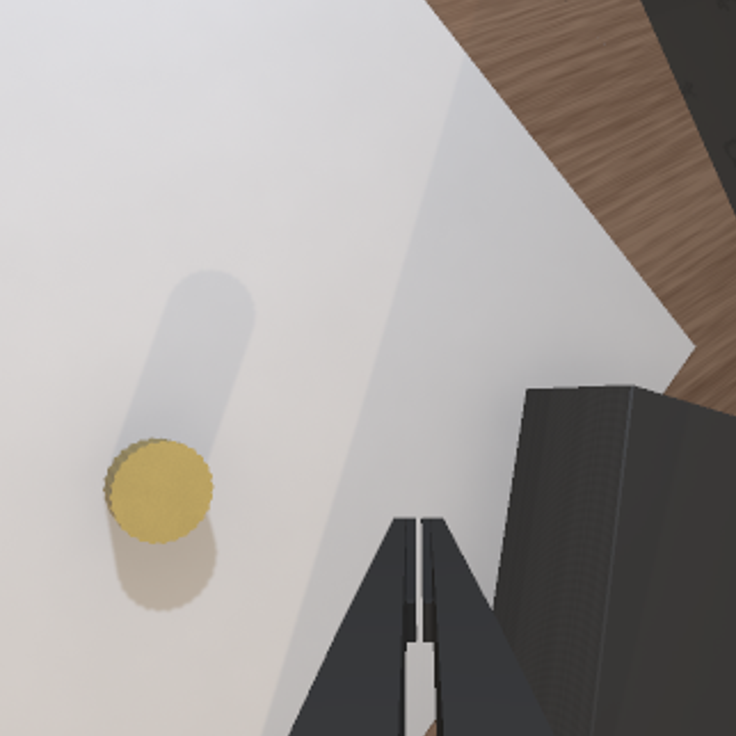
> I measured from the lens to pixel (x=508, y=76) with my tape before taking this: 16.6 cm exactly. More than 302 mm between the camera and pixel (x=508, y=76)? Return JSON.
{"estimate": false}
